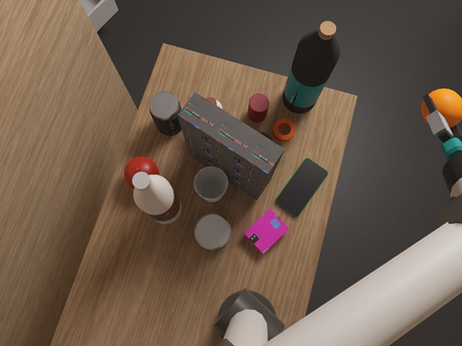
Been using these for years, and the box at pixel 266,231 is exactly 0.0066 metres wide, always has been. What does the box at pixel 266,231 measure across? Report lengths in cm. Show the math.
0.0066 metres can't be right, so I'll go by the picture.
Distance from the camera ≈ 95.9 cm
Endpoints: (252, 244), (279, 218)
Apparent size = √((279 − 252)² + (244 − 218)²) = 37 px
Focal length ≈ 410 px
True size = distance from the camera × apparent size / focal length = 95.9 × 37 / 410 = 8.7 cm
